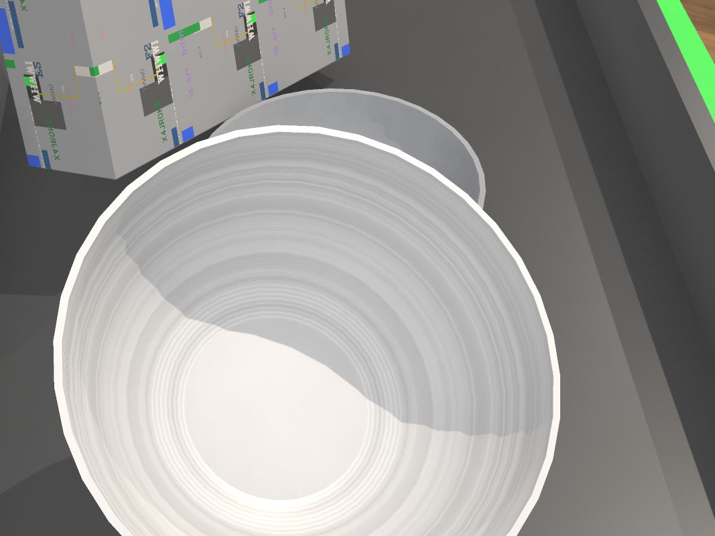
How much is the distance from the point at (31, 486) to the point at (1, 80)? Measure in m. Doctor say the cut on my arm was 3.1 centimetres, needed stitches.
0.287 m
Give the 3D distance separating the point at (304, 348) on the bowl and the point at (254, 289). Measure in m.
0.035 m
